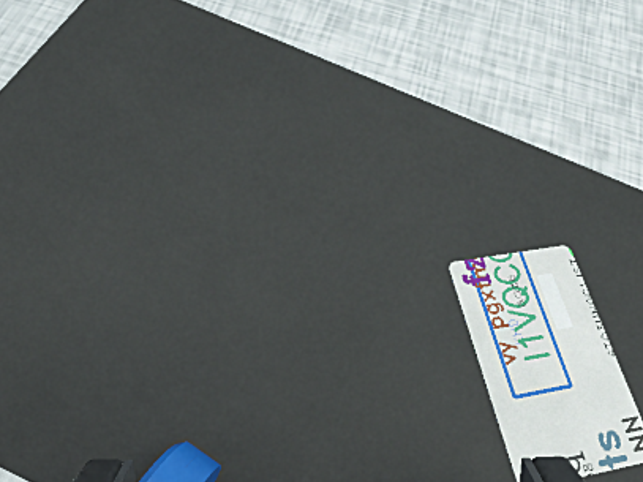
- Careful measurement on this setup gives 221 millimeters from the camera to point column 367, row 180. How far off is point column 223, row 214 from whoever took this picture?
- approximately 208 millimeters
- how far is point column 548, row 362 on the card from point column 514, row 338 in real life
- approximately 13 millimeters
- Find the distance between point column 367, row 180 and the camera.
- 221 millimeters
